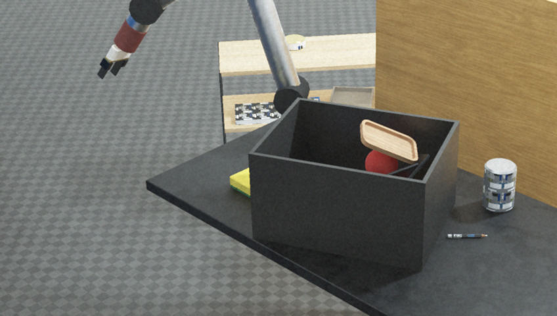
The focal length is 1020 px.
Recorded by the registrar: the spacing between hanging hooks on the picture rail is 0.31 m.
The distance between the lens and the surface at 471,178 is 2.55 m.
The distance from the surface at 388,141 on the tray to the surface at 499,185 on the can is 0.28 m.
